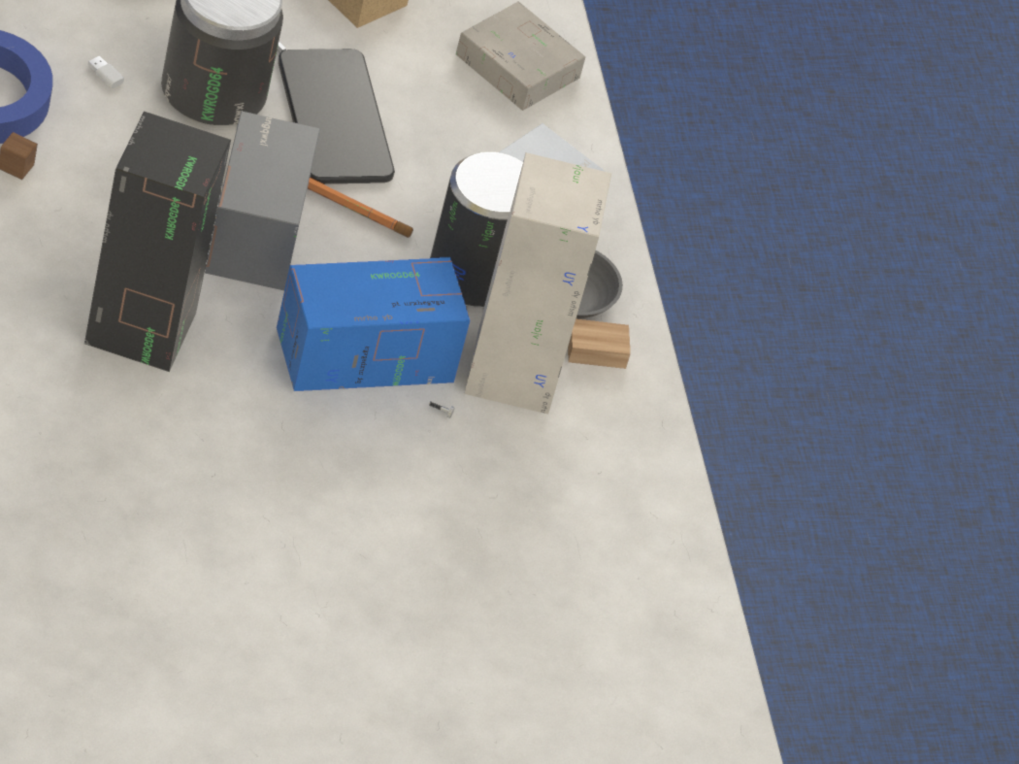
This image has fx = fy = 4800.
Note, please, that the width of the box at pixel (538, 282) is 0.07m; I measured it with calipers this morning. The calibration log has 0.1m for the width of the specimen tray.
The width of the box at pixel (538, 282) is 0.07m.
